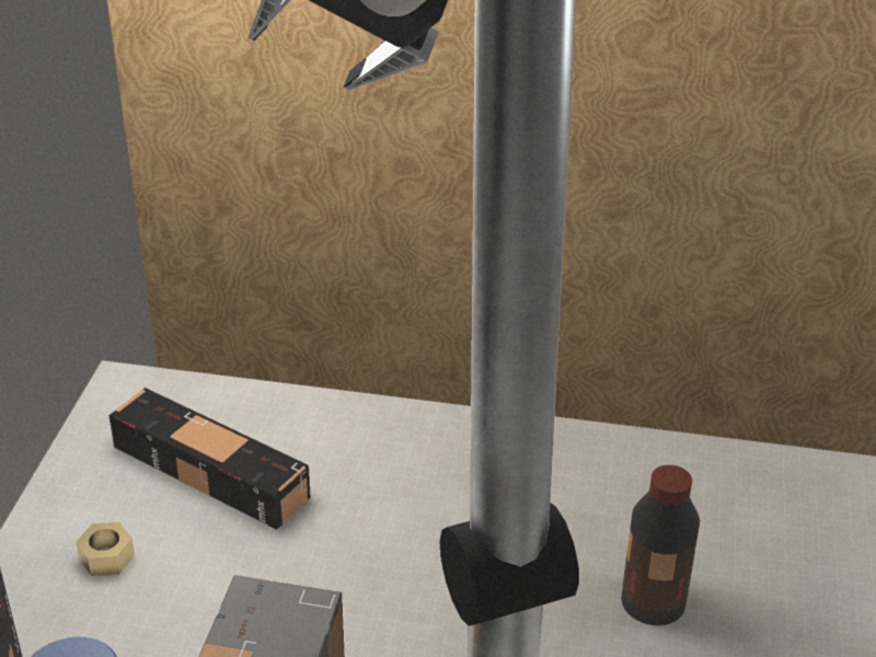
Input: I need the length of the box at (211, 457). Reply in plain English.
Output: It measures roughly 18.7 cm.
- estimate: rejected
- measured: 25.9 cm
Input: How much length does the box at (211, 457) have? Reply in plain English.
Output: 25.9 cm.
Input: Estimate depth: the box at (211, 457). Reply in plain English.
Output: The depth is 163.5 cm.
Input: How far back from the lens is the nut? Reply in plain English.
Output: The camera is 154.3 cm from the nut.
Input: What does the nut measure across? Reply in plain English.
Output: 6 cm
